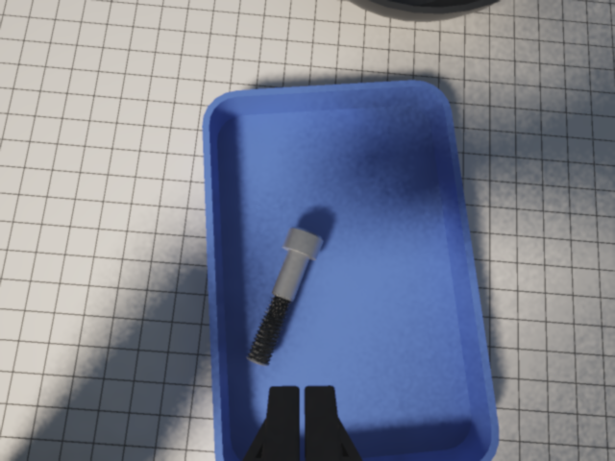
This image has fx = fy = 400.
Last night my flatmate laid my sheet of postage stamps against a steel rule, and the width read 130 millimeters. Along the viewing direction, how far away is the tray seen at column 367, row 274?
I'd say 174 millimeters.
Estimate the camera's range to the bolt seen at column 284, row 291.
It's about 159 millimeters away.
